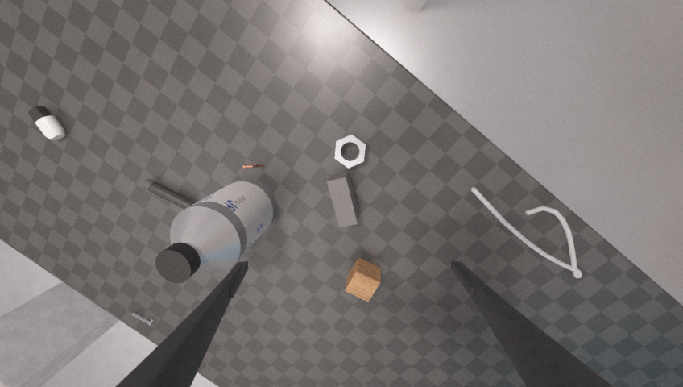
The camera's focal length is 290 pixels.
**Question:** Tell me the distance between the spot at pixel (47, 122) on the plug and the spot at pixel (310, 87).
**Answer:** 327 mm

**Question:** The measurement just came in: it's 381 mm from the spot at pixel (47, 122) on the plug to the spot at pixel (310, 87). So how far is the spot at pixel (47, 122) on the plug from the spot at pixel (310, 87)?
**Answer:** 381 mm

